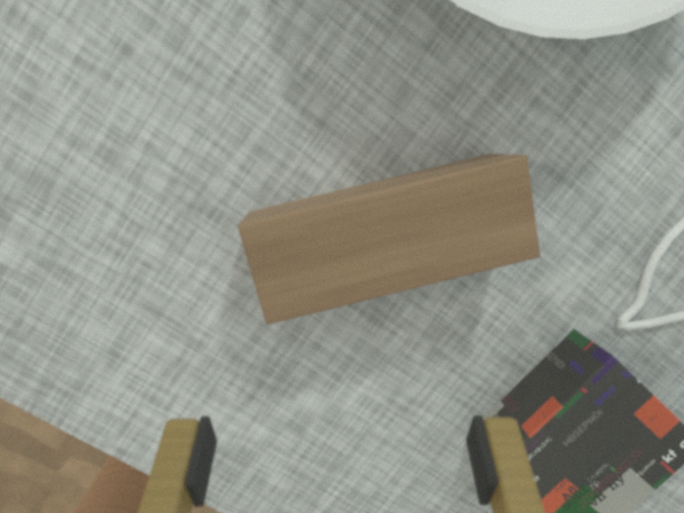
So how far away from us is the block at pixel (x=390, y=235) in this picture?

18.6 centimetres.

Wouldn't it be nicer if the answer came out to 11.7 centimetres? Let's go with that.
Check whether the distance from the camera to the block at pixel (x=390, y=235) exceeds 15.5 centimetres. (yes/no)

Yes.

